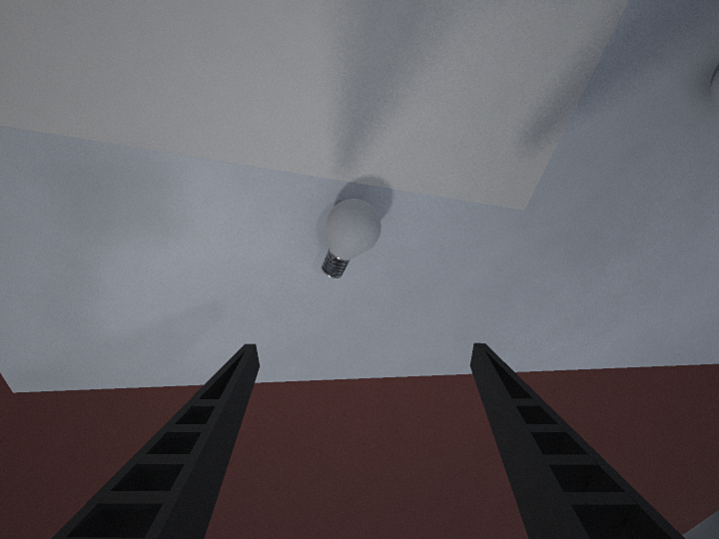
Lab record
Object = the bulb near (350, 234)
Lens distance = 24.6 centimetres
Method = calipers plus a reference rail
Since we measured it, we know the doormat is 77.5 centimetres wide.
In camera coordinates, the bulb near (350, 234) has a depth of 24.6 centimetres.
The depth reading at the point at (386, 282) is 32.6 centimetres.
